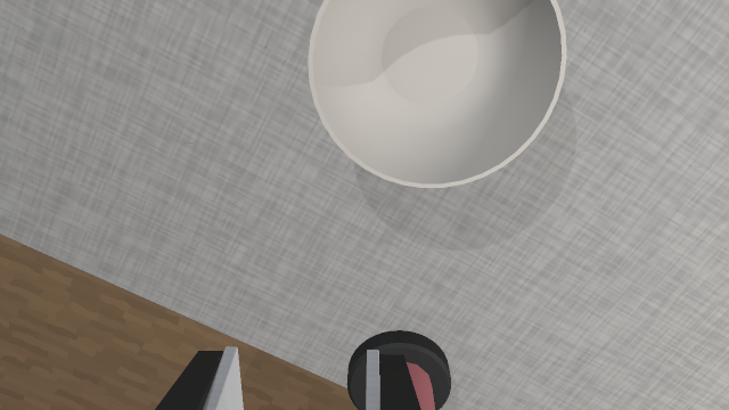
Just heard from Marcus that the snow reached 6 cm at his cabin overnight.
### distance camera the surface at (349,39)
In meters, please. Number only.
0.372

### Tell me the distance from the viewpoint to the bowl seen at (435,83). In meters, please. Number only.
0.396

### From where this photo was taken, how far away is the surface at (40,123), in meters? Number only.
0.416

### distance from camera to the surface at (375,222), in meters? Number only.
0.444

